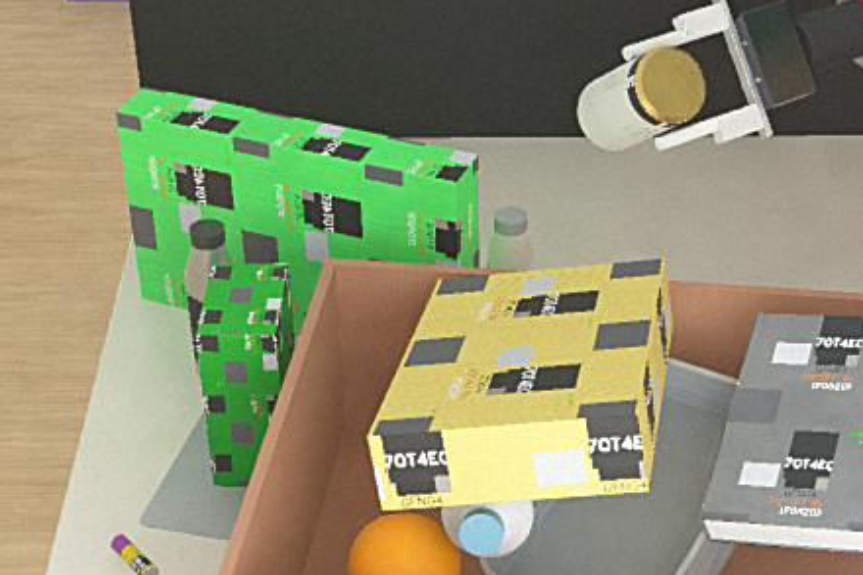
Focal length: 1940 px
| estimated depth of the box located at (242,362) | 5 feet. |
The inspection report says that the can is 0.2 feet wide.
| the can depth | 5.2 feet. |
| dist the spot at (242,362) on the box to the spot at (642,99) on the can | 1.3 feet. |
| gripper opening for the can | 0.2 feet. |
